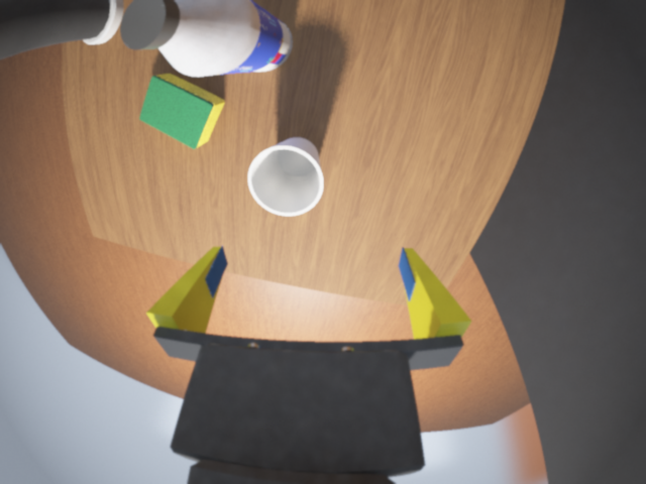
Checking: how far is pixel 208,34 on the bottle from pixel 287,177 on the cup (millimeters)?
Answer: 230 mm.
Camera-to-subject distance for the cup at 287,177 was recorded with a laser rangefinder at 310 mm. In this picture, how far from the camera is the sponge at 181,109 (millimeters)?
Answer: 239 mm.
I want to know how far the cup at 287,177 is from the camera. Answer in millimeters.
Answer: 310 mm.
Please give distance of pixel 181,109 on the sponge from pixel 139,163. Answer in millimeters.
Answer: 144 mm.
